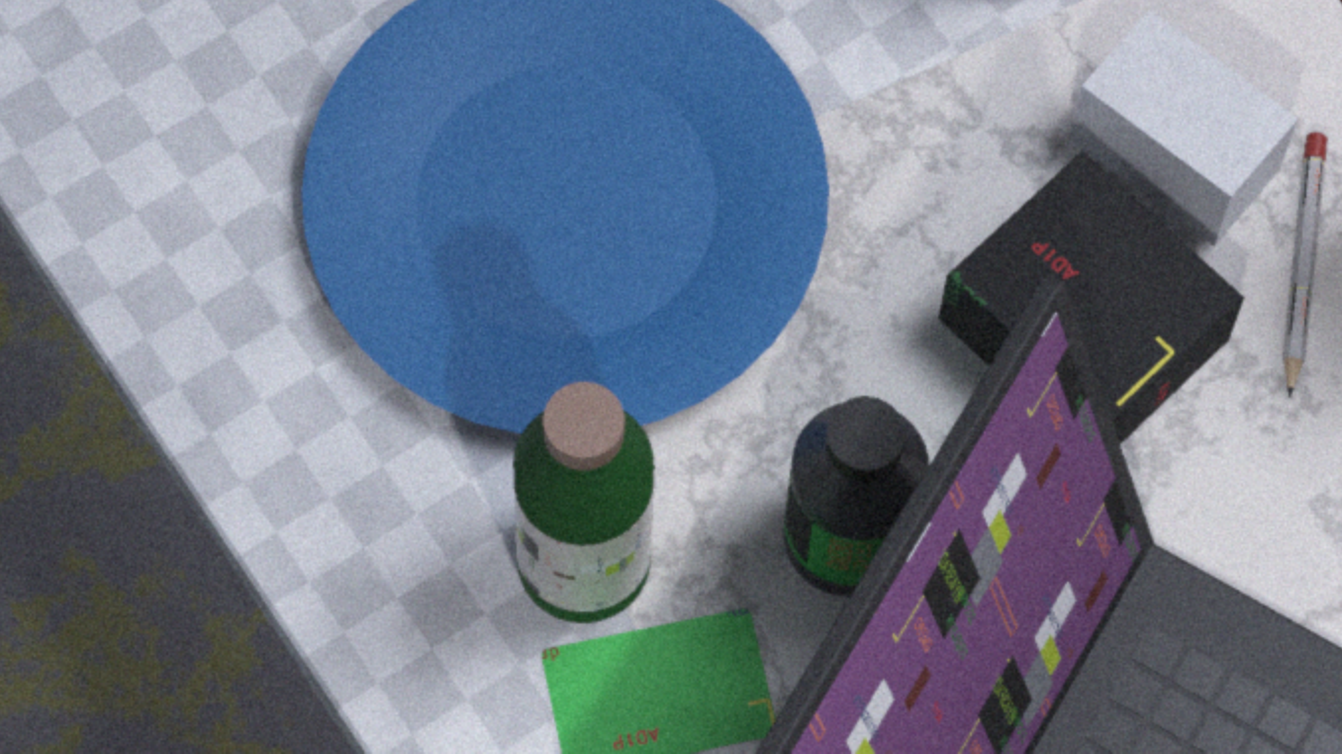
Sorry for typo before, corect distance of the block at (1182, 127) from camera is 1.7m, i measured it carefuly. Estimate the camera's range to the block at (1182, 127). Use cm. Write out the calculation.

Distance from the camera ~ 170.0 cm (from the question)
Answer: 170.0 cm
